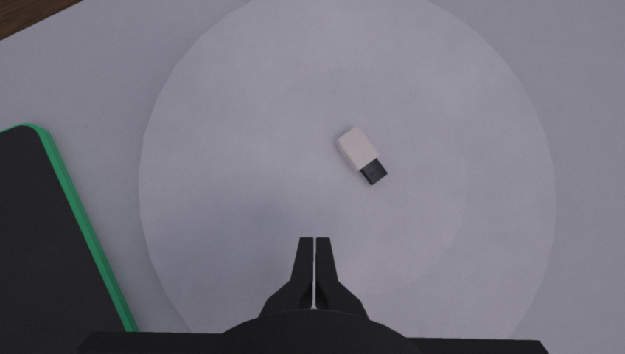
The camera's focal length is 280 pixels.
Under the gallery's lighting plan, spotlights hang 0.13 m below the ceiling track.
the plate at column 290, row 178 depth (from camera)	0.169 m.
